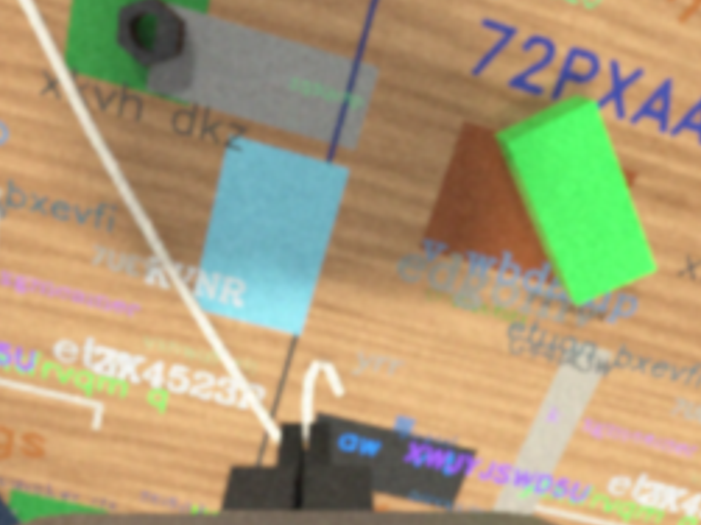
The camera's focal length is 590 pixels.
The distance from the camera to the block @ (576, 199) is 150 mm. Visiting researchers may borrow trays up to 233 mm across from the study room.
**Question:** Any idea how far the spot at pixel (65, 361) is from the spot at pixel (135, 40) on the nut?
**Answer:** 98 mm

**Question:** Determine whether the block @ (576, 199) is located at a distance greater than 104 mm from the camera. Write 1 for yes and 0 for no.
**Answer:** 1

